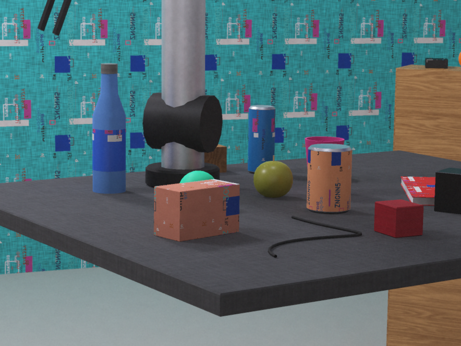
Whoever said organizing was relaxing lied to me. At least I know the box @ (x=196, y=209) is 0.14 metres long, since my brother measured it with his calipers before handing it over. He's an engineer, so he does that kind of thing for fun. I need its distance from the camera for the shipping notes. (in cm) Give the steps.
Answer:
Physical size ≈ 14.0 cm (from the question)
Endpoints: (154, 215), (239, 205)
Apparent size = √((239 - 154)² + (215 - 205)²) = 86 px
Focal length ≈ 1290 px
Depth = focal length · physical size / apparent size = 1290 · 14.0 / 86 = 210.0 cm
